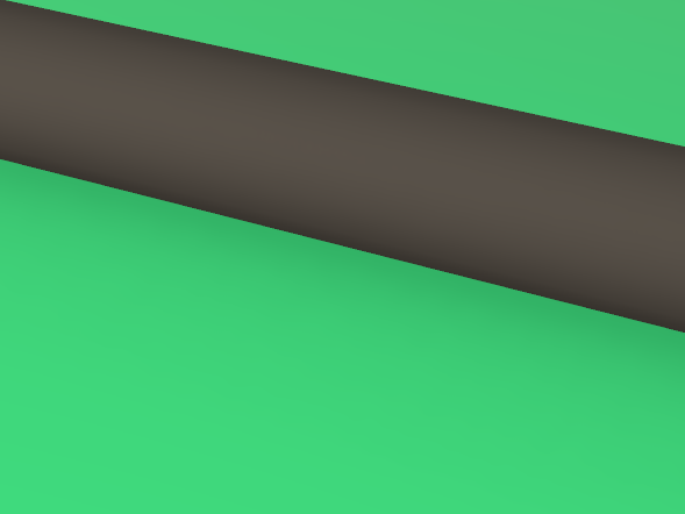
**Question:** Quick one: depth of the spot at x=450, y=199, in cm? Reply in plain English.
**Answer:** Somewhere near 20.8 centimetres.

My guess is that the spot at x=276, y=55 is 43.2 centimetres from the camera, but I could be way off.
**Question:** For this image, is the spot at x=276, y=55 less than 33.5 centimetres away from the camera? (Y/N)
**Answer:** Y

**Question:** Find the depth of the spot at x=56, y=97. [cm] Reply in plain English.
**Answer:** That's 22.4 centimetres.

